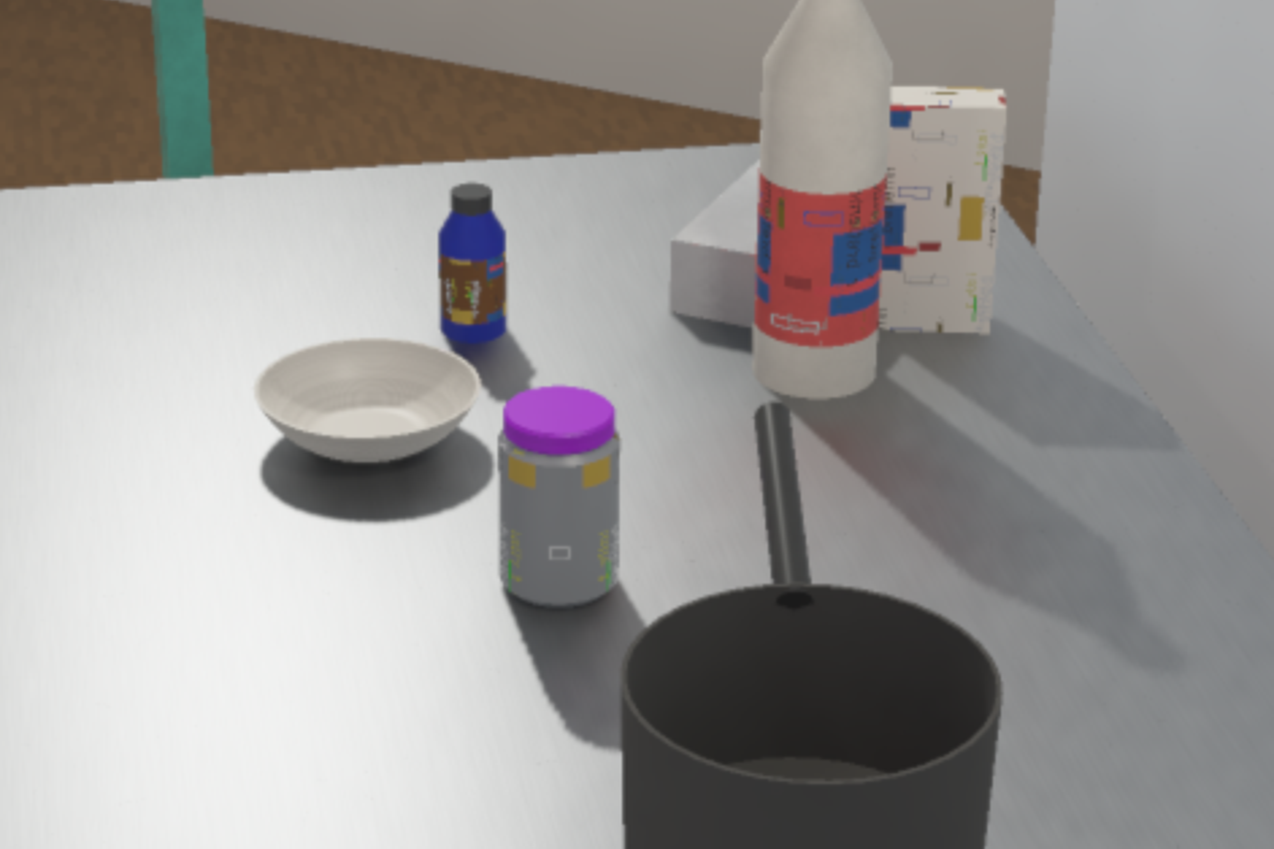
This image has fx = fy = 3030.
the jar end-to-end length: 0.13m
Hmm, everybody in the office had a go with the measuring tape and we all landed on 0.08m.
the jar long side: 0.08m
